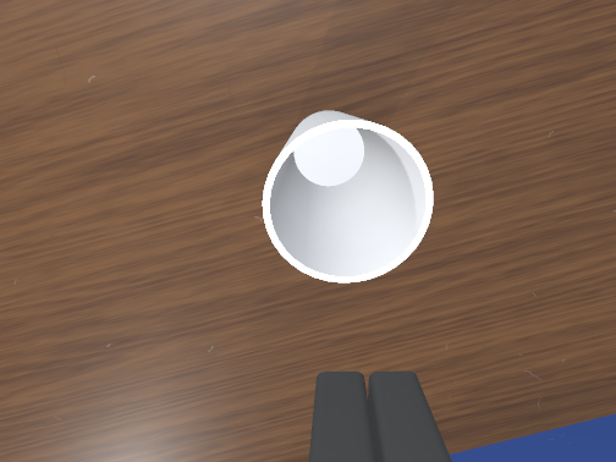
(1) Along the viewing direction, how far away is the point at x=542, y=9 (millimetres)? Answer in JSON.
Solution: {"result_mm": 270}
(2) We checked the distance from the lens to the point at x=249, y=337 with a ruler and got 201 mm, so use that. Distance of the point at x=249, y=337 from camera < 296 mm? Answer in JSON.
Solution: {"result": true}
